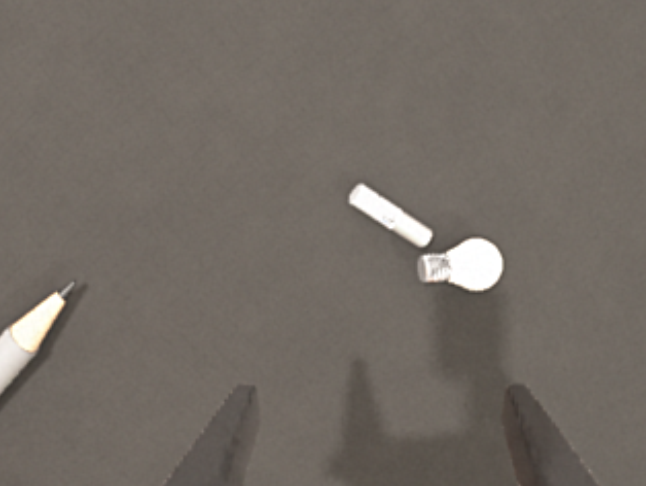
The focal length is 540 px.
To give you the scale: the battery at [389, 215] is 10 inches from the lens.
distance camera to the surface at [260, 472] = 11.4 inches.
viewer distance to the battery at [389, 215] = 10 inches.
